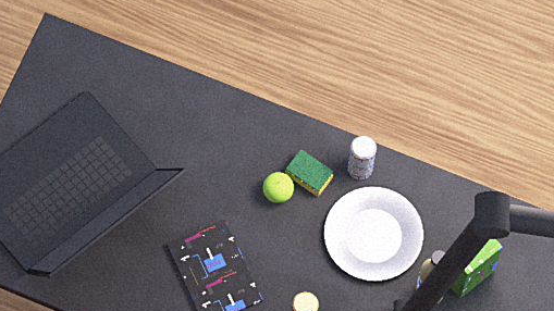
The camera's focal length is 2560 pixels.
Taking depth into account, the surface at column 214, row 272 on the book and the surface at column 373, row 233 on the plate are 0.34 m apart.
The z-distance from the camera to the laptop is 5.39 m.
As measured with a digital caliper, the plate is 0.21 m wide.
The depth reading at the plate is 5.49 m.
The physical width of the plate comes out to 0.21 m.
